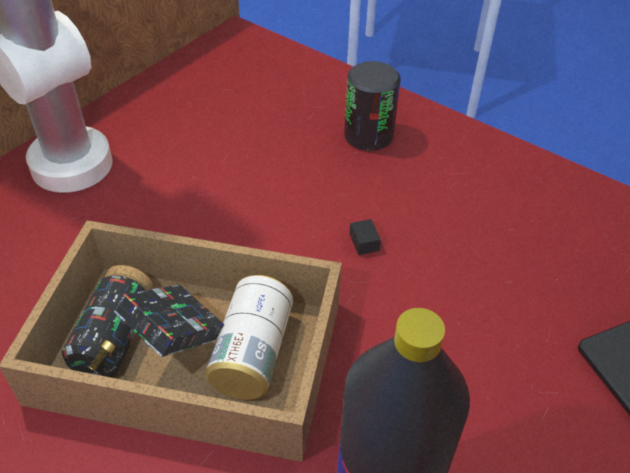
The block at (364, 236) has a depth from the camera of 88 cm.
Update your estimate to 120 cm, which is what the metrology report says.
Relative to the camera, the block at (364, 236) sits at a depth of 120 cm.
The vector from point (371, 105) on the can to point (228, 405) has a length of 65 cm.
